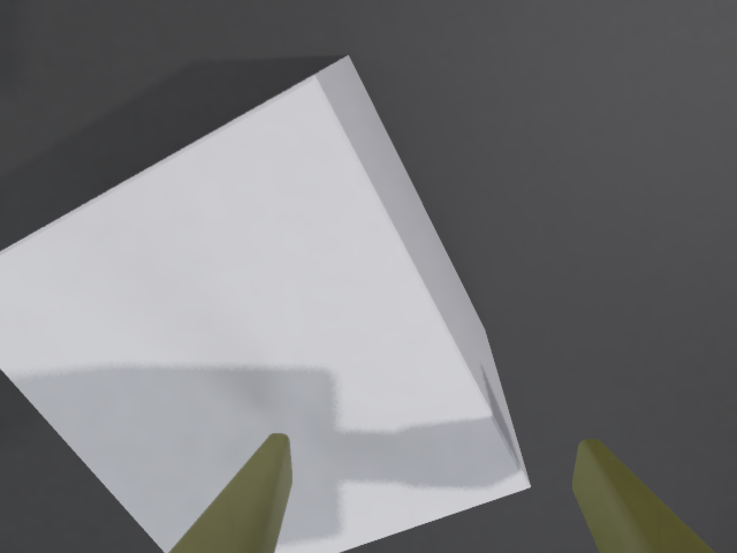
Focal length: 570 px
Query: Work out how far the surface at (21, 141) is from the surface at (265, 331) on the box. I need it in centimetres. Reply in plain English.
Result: A straight line from the surface at (265, 331) on the box to the surface at (21, 141) would be 15.2 cm long.
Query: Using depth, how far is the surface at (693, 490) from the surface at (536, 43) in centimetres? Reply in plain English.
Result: The segment joining the surface at (693, 490) and the surface at (536, 43) has a length of 22.7 cm.
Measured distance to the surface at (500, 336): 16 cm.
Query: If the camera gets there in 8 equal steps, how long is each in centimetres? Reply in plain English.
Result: It works out to 2 cm.
